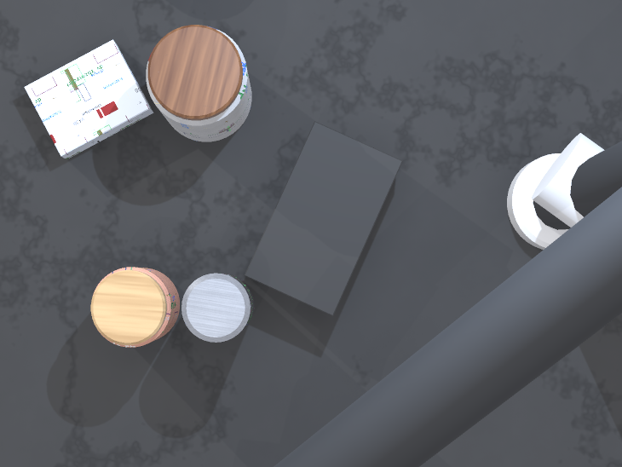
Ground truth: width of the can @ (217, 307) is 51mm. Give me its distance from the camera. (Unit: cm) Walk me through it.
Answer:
Physical span = 5.1 cm (given)
Opposite edges: (191, 332), (242, 280)
Span in the image = √((242 - 191)² + (332 - 280)²) = 73 px
Focal length ≈ 1370 px
Depth = focal length · physical span / span in the image = 1370 · 5.1 / 73 = 95.7 cm
